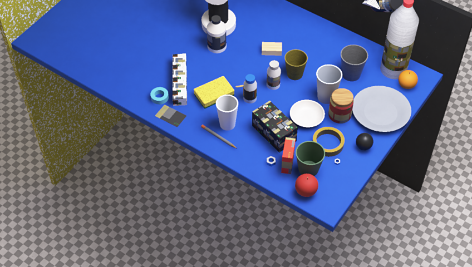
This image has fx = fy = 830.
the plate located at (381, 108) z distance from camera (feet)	8.6
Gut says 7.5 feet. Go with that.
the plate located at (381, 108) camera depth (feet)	8.6
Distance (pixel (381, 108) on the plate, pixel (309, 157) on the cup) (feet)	1
